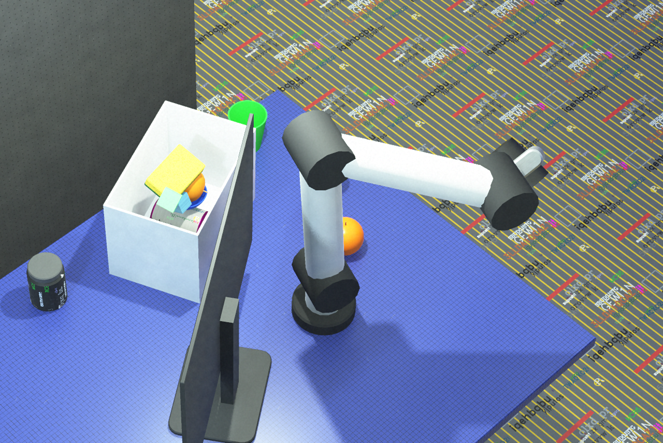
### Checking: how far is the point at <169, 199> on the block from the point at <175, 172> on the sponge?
8 cm

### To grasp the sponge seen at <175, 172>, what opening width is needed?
7 cm

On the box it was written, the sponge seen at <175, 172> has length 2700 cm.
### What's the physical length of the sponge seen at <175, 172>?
About 11 cm, going by the photo. Is 2700 cm a typo?

